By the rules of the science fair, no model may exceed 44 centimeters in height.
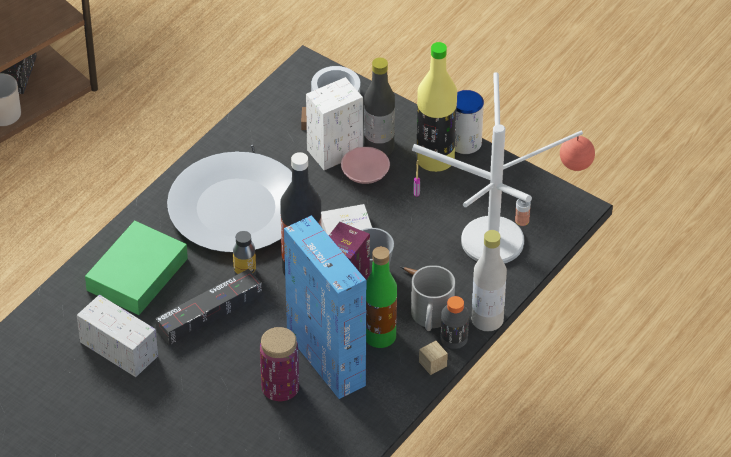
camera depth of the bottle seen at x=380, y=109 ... 501 centimeters
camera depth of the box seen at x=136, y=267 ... 486 centimeters
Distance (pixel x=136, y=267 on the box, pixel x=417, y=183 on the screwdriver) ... 55 centimeters
